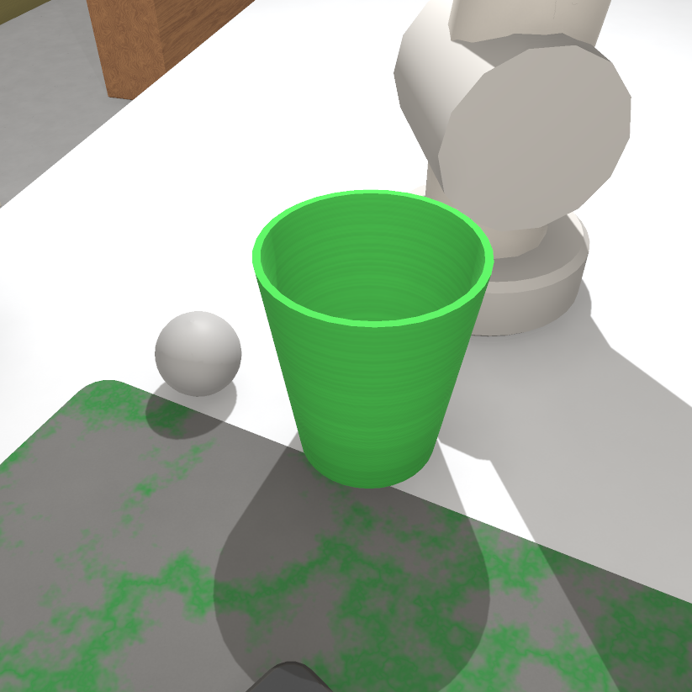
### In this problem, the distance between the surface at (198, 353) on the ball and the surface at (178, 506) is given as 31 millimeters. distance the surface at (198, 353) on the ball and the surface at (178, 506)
31 millimeters

